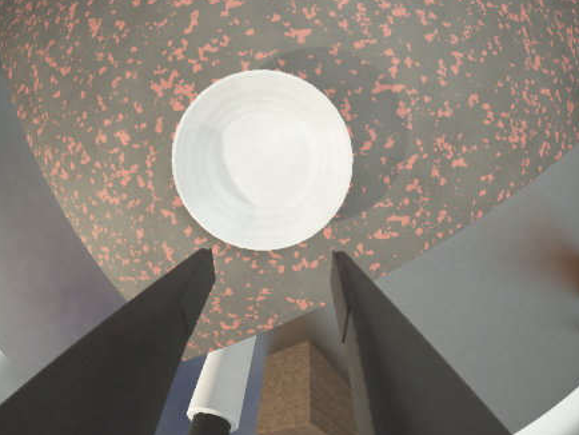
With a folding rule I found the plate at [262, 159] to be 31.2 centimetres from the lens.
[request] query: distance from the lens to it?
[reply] 31.2 centimetres
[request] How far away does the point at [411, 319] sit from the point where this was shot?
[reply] 162.1 centimetres
